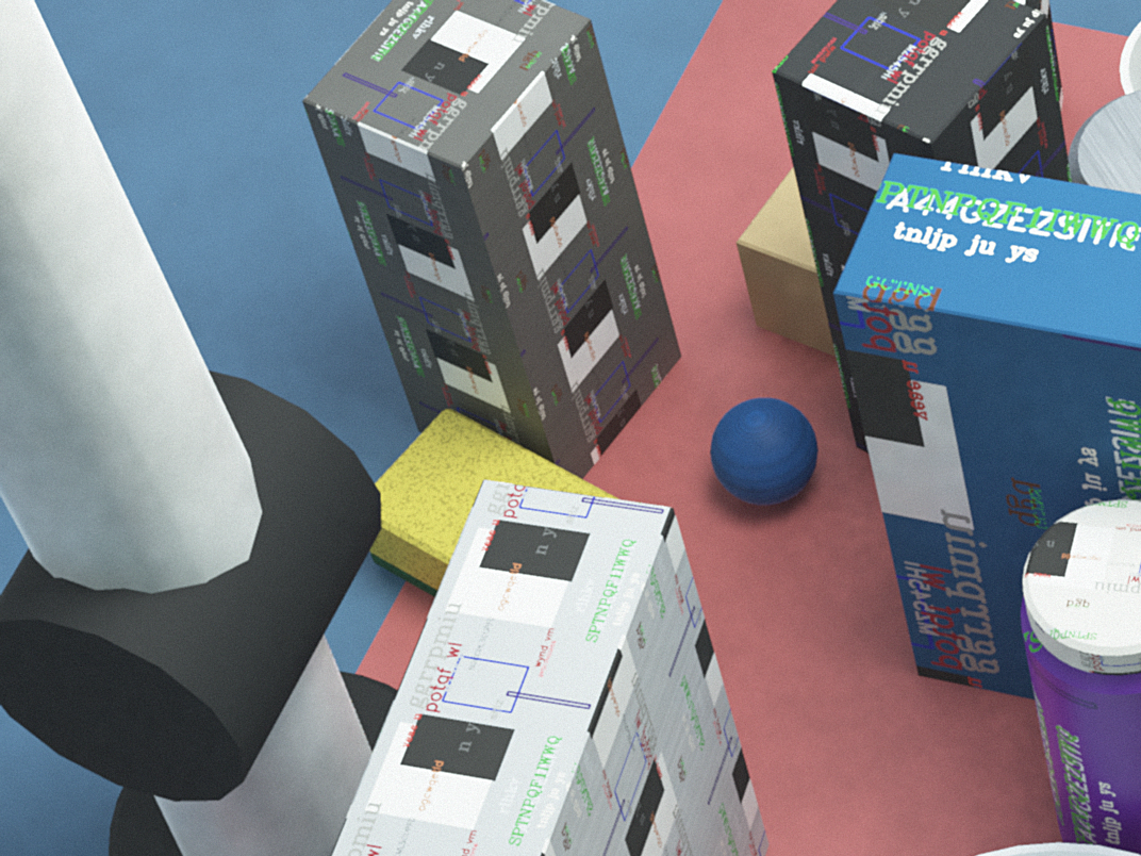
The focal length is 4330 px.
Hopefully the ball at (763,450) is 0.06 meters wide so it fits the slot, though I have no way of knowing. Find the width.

Probably around 0.04 meters.

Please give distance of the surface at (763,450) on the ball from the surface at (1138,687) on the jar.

About 0.24 meters.

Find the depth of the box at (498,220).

The camera is 1.51 meters from the box at (498,220).

